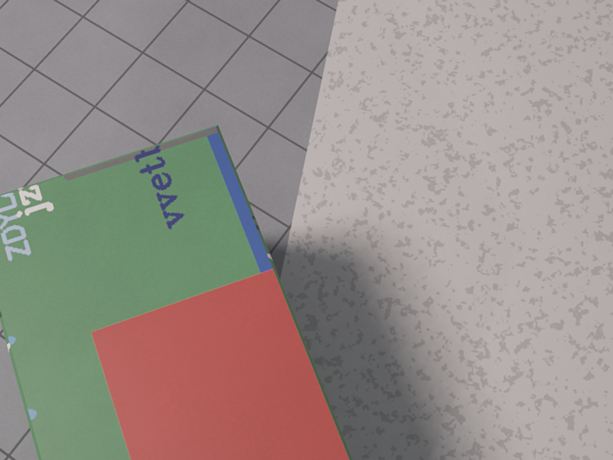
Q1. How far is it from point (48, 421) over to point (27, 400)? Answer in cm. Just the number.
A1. 0.7

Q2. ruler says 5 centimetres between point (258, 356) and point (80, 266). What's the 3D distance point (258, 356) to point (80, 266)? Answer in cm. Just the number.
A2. 5

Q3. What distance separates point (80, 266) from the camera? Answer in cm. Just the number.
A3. 24.5

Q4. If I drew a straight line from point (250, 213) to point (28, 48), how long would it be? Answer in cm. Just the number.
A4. 15.4

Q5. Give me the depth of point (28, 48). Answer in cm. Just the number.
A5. 36.3

